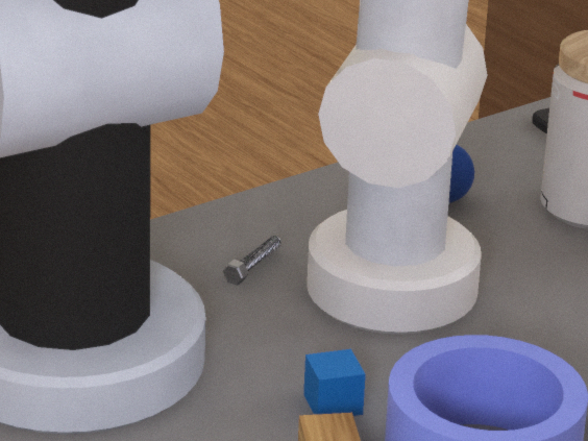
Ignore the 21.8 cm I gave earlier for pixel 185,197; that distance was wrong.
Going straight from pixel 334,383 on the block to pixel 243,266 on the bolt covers 15 cm.
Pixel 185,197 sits 318.9 cm from the camera.
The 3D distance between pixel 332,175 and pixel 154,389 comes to 30.7 cm.
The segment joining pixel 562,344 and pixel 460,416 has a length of 10.6 cm.
